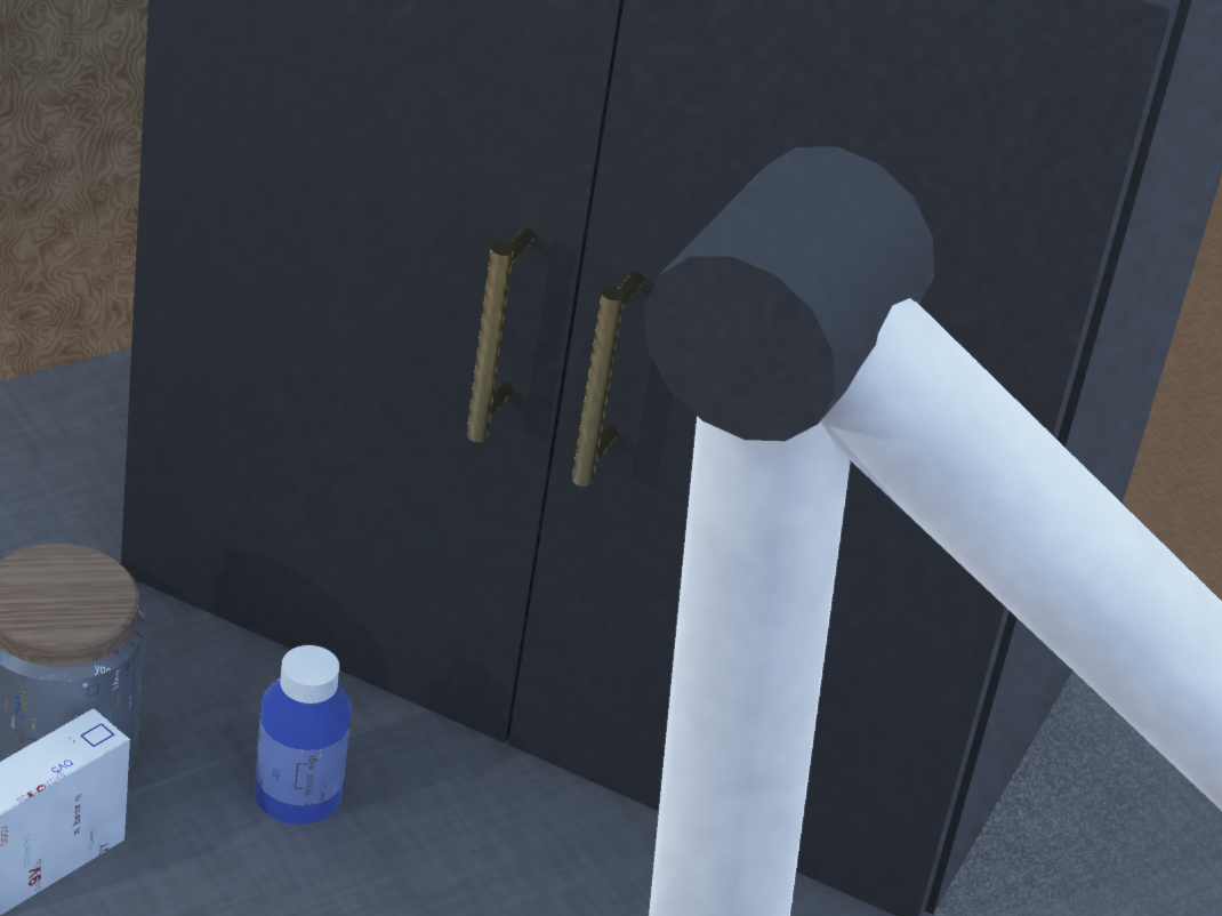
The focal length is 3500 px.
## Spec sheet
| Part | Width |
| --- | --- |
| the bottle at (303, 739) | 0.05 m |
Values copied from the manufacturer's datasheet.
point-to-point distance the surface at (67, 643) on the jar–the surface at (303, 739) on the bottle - 0.15 m
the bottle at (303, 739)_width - 0.05 m
